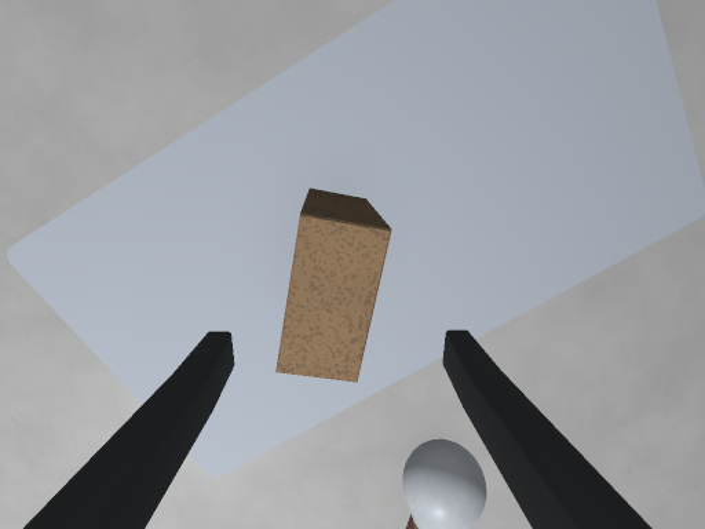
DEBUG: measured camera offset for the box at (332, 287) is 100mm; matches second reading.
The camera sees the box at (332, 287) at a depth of 100mm.
